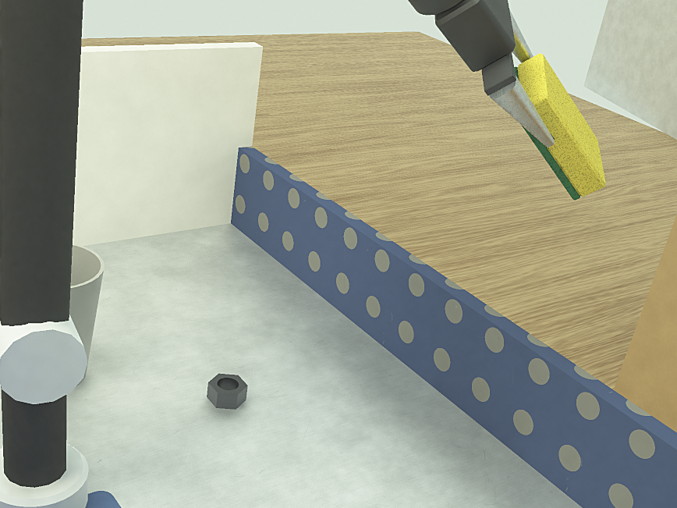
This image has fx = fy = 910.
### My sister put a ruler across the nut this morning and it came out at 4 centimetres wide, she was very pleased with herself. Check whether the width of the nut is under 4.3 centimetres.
Yes

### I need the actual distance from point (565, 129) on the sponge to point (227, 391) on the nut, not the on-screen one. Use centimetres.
41.6

